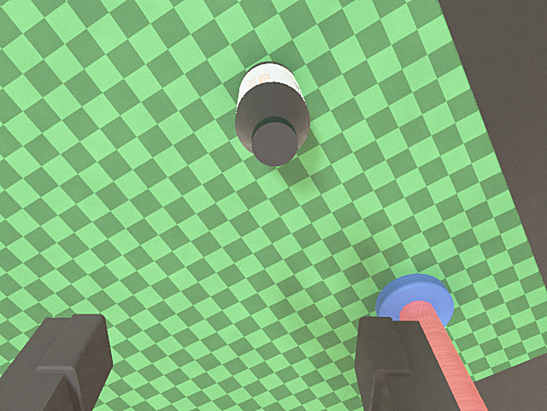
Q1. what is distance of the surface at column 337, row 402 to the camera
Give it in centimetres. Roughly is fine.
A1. About 62 cm.

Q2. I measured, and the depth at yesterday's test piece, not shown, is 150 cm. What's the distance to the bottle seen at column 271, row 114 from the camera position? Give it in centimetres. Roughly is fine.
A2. About 29 cm.

